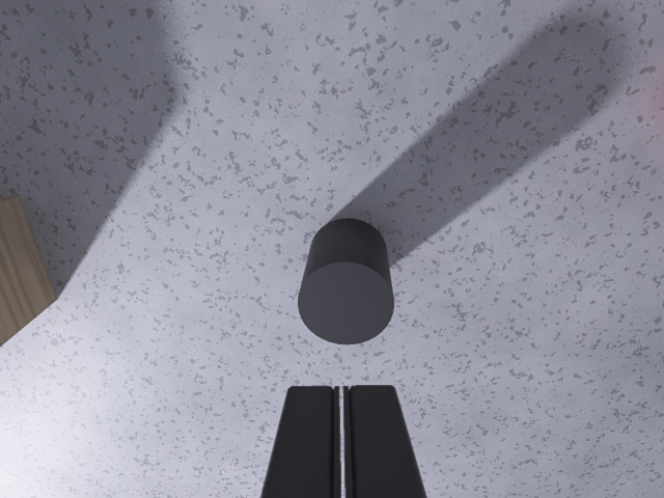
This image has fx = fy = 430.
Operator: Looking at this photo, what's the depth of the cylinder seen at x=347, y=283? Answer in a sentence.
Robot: The camera sees the cylinder seen at x=347, y=283 at a depth of 0.155 meters.
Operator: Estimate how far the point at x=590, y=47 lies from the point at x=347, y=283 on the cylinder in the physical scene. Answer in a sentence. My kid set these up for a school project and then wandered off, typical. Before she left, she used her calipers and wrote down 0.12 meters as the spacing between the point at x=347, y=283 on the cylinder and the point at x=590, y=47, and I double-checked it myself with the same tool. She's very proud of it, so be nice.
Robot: The 3D distance between the point at x=347, y=283 on the cylinder and the point at x=590, y=47 comes to 0.12 meters.
